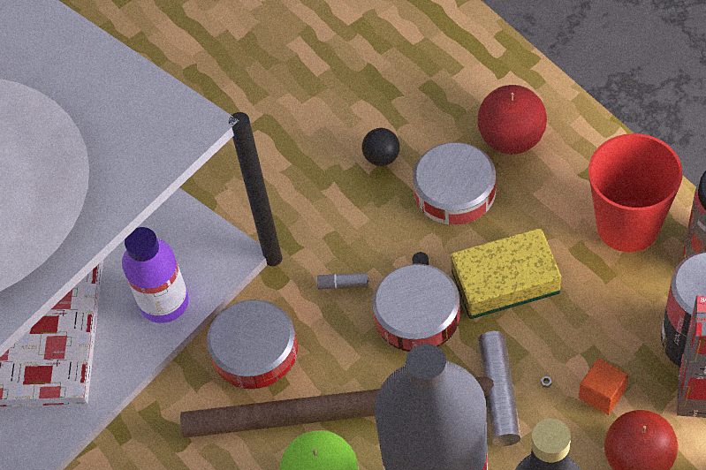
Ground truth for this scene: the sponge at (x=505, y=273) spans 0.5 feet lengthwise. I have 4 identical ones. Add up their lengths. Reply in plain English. Going by the figure you gave, it's 2 feet.
